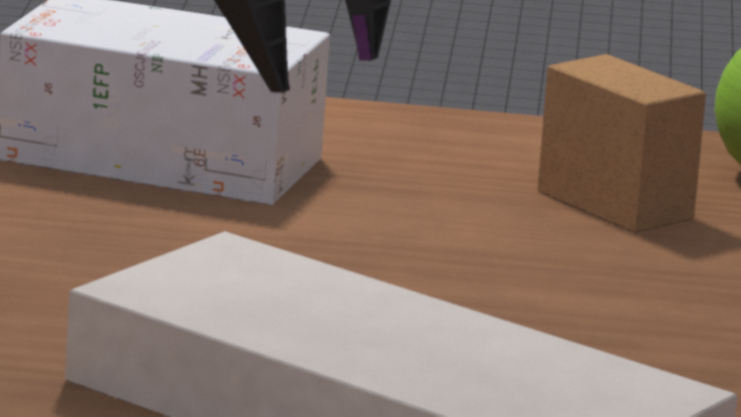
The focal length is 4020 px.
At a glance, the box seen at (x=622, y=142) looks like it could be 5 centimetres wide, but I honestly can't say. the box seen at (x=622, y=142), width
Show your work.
Distance from the camera ≈ 187.1 cm
Opposite edges: (543, 135), (700, 150)
Size in pixels = √((700 − 543)² + (150 − 135)²) = 158 px
Physical size = distance from the camera × size in pixels ÷ focal length = 187.1 × 158 ÷ 4020 = 7.4 cm
